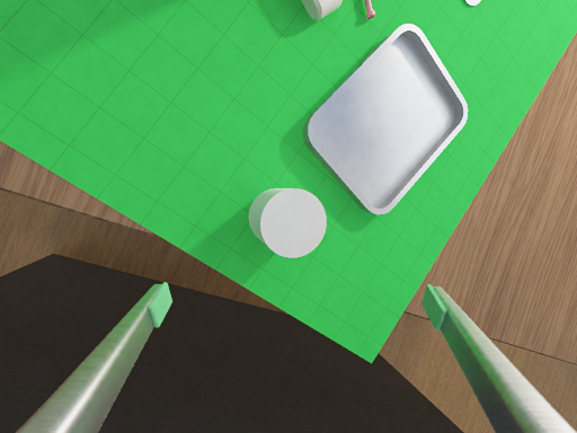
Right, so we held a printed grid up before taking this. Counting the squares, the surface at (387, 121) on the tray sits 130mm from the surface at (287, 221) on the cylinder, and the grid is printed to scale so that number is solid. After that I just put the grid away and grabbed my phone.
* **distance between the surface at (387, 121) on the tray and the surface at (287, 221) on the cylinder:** 130mm.
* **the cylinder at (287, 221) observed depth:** 171mm.
